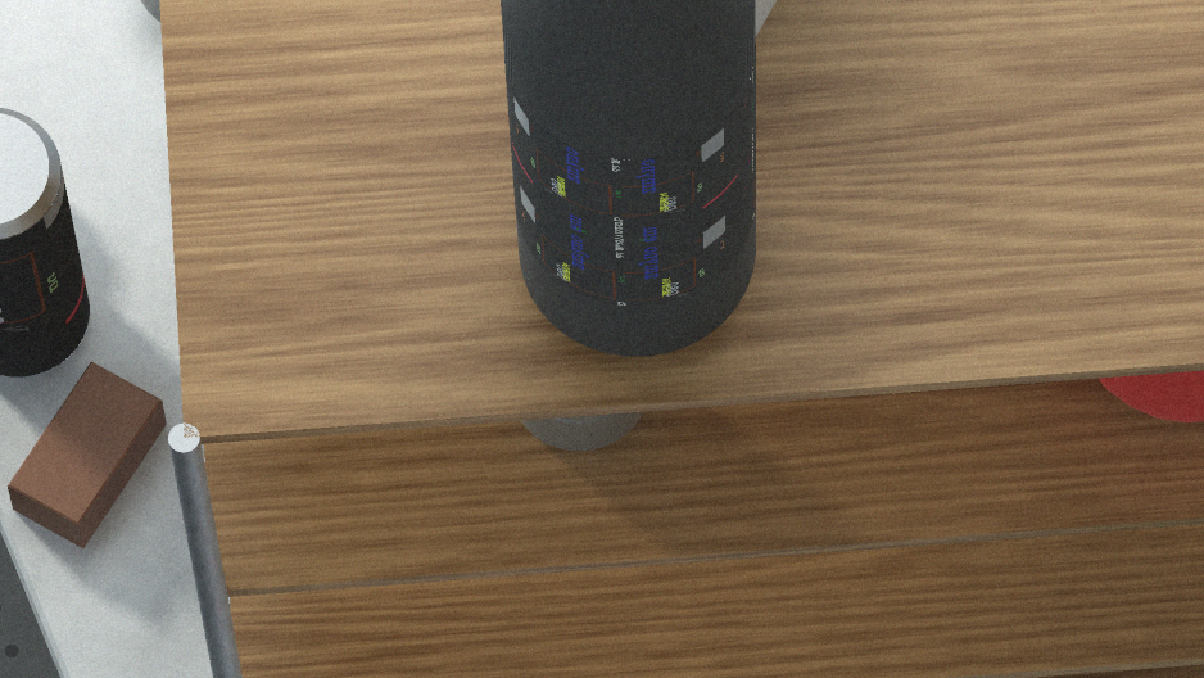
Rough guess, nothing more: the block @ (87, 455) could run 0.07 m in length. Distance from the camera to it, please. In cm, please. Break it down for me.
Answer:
Real span ~ 6.2 cm
Edges: (40, 524), (133, 385)
Apparent span = sqrt((133 - 40)**2 + (524 - 385)**2) = 167 px
Focal length ~ 7620 px
Depth = focal length * real span / apparent span = 7620 * 6.2 / 167 = 282.9 cm
